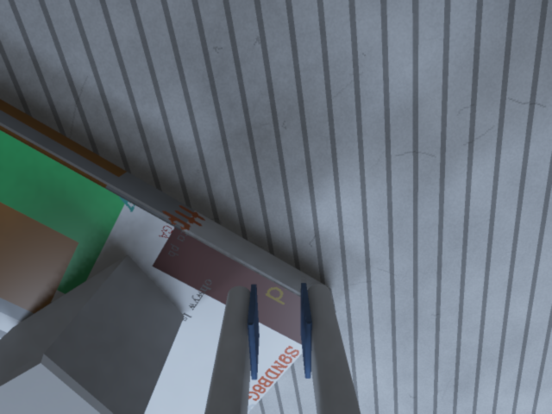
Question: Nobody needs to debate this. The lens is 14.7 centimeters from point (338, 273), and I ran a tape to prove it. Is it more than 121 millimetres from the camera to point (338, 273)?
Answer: Yes.

